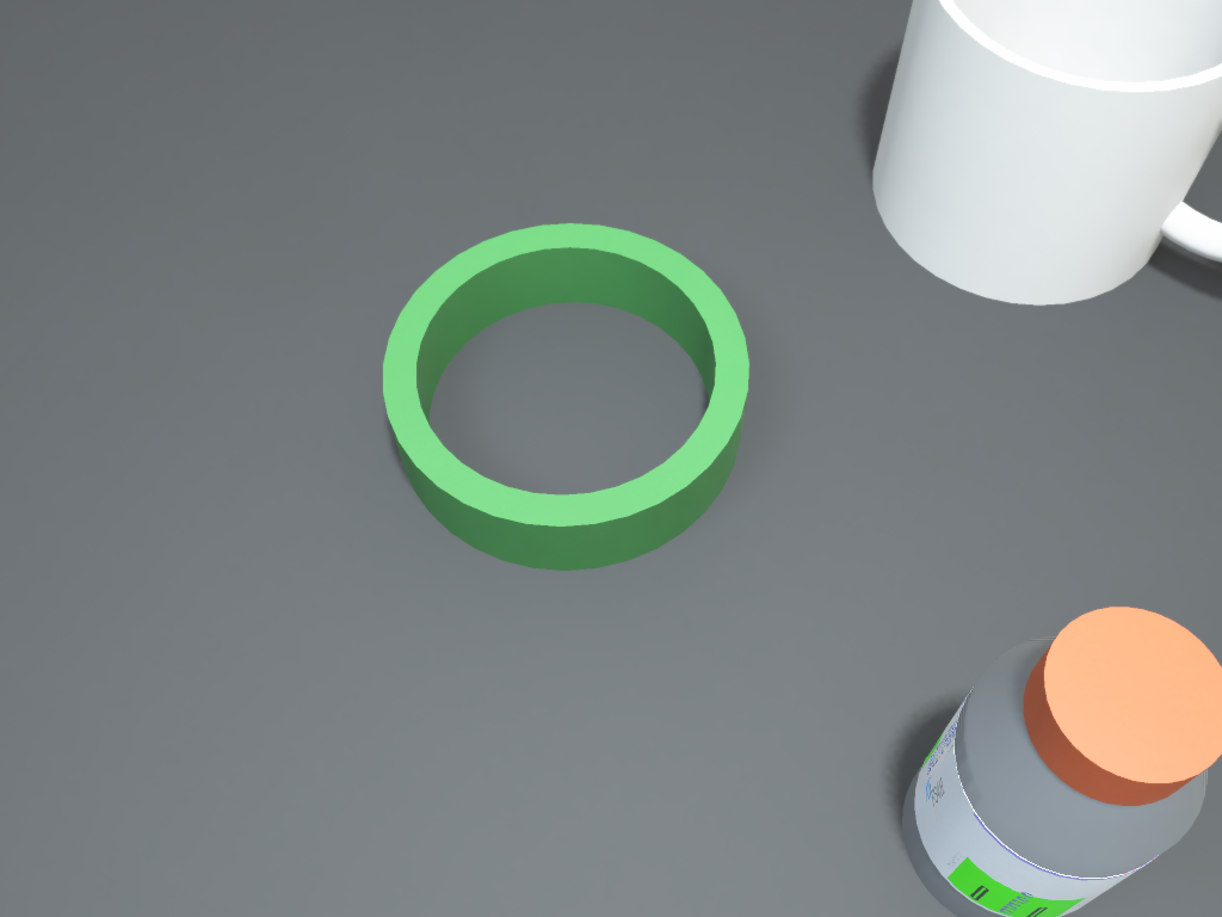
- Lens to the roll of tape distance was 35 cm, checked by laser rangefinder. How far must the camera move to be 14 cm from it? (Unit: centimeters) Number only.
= 21
